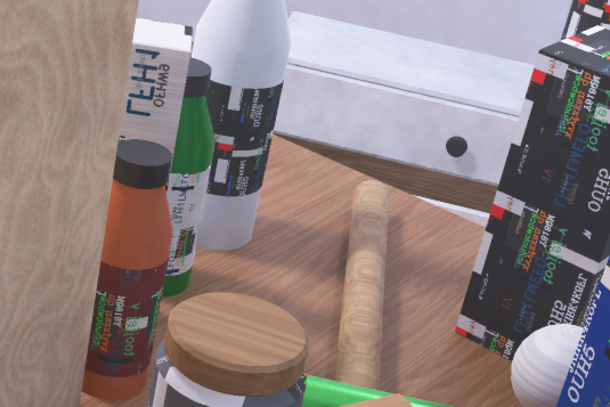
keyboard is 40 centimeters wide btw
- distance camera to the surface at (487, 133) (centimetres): 184.7
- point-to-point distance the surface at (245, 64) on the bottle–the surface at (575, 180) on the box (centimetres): 20.5
